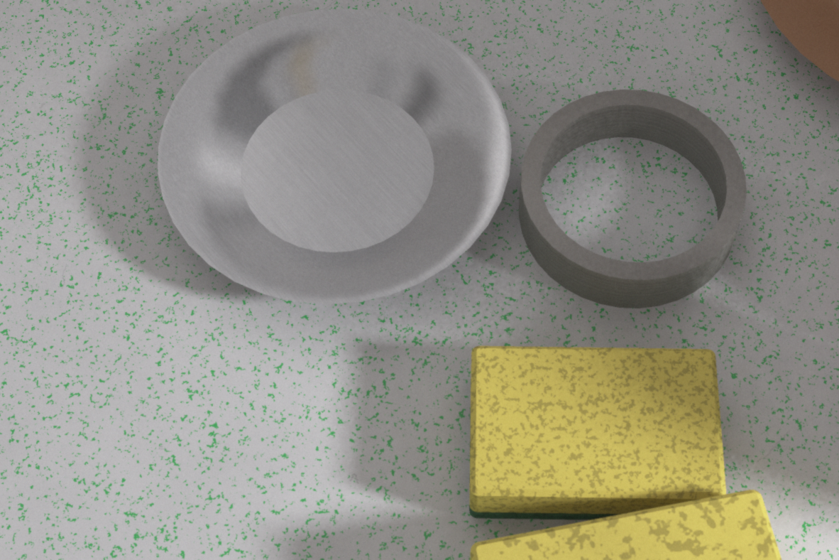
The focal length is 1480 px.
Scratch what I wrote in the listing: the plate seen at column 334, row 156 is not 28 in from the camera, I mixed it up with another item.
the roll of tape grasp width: 3.6 in
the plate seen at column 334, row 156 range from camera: 24.8 in
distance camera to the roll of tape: 24.9 in
